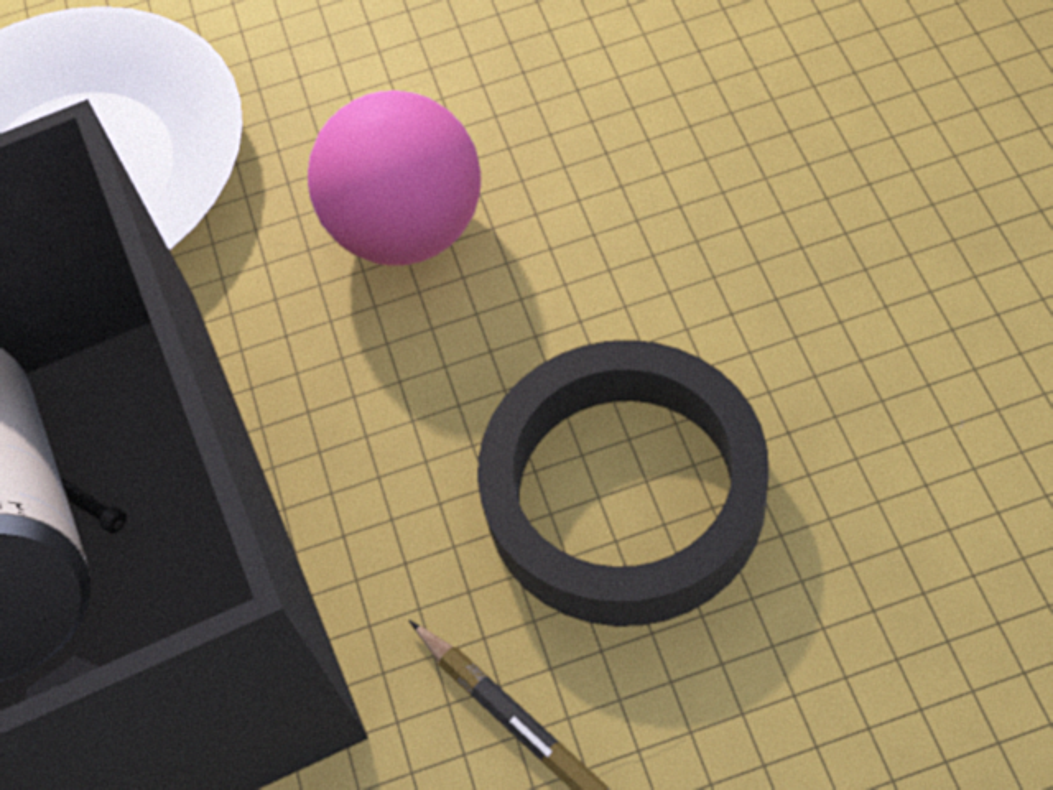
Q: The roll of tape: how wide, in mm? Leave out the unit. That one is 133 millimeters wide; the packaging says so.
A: 133
